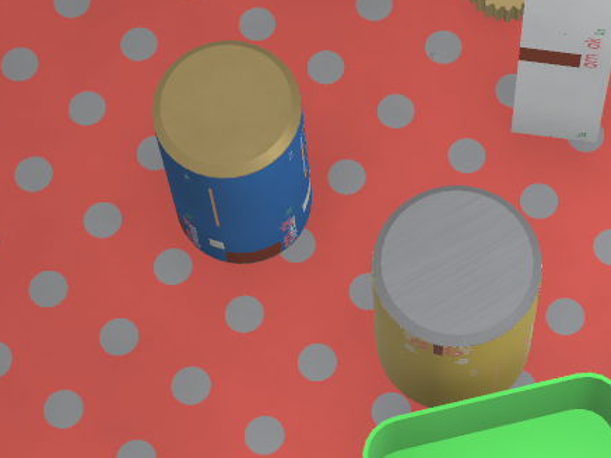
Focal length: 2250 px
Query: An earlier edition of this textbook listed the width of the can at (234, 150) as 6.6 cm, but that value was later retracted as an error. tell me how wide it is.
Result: Roughly 6.3 cm.
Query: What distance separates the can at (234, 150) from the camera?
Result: The depth is 98.1 cm.
